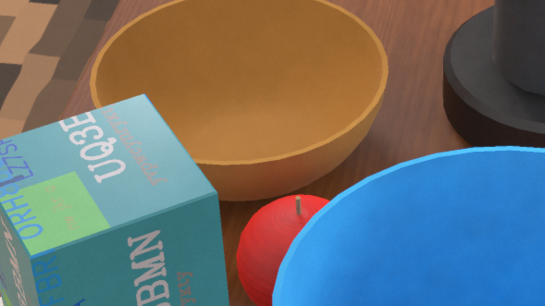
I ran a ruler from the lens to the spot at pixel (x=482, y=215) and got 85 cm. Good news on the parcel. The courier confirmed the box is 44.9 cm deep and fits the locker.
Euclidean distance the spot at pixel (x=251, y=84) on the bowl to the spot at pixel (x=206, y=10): 5.6 cm
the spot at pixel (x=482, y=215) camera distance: 85 cm
